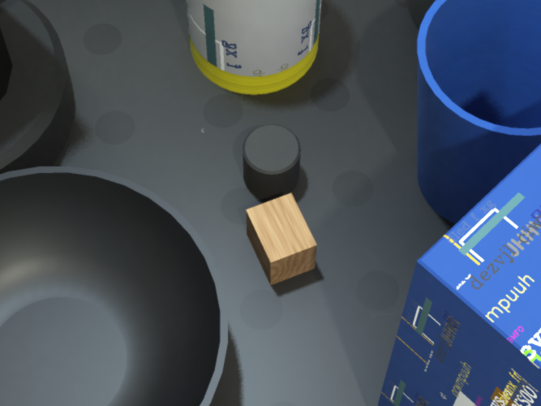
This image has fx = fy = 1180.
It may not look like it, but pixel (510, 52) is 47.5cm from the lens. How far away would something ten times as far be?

475cm

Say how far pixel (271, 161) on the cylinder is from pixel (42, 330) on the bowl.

11.5cm

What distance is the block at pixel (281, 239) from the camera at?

47cm

